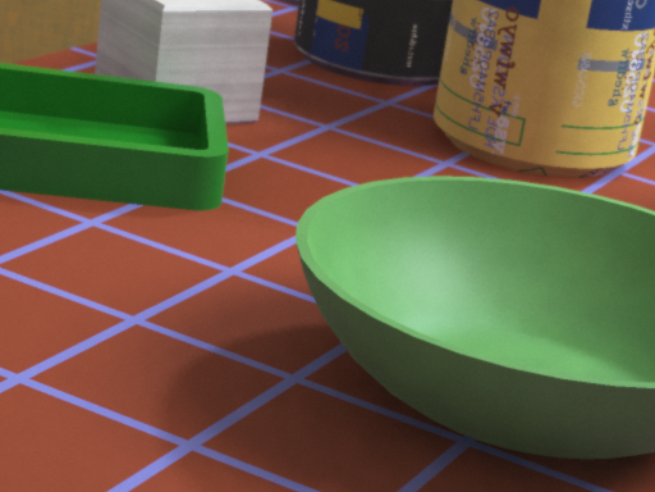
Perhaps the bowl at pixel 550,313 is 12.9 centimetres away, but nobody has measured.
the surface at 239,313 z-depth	49.7 centimetres
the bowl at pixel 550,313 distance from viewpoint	50.7 centimetres
